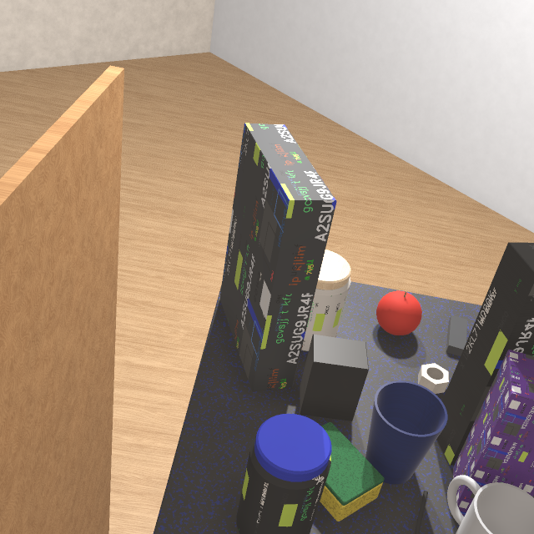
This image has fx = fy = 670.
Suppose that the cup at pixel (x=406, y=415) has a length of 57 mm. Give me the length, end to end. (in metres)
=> 0.057 m
